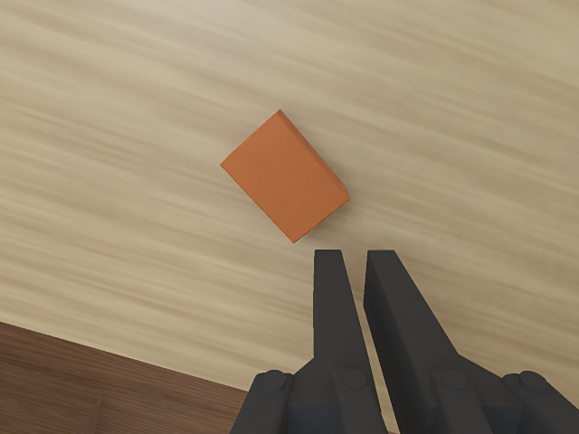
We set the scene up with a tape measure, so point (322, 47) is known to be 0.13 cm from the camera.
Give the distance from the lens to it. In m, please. Roughly 0.132m. The 0.13 cm figure must have the wrong number or unit.
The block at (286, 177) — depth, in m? Looks like 0.129m.
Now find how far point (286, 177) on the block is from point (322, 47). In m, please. It's about 0.046m.
